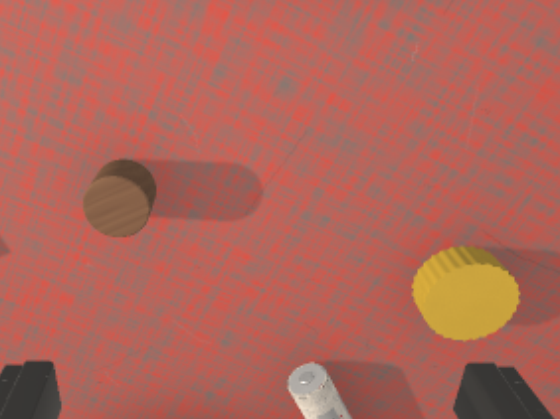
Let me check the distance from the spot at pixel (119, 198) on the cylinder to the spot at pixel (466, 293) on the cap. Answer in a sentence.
The direct distance between the spot at pixel (119, 198) on the cylinder and the spot at pixel (466, 293) on the cap works out to 6.1 in.
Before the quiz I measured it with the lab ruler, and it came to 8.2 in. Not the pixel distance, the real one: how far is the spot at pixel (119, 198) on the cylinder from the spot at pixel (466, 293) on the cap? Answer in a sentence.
The straight-line distance between the spot at pixel (119, 198) on the cylinder and the spot at pixel (466, 293) on the cap is 8.2 in.
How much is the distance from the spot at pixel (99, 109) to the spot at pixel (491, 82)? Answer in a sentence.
The direct distance between the spot at pixel (99, 109) and the spot at pixel (491, 82) works out to 8.3 in.
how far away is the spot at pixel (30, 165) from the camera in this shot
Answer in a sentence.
The spot at pixel (30, 165) sits 10.9 in from the camera.
